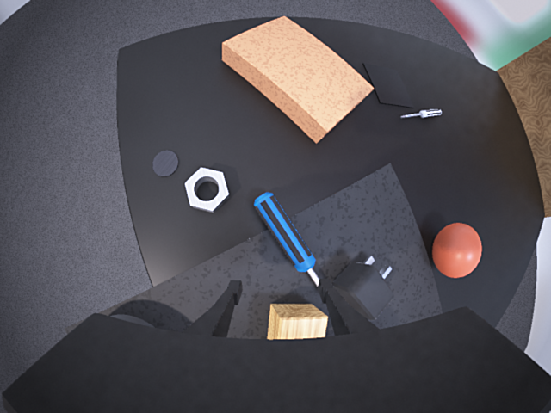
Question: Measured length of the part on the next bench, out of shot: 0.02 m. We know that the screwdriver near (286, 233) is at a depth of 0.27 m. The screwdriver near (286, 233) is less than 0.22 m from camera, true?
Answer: no

